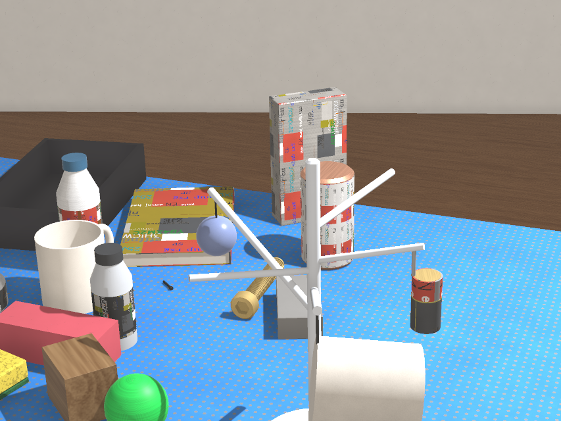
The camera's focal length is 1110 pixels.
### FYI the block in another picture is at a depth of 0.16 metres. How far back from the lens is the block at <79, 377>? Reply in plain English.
The block at <79, 377> is at a depth of 1.065 metres.

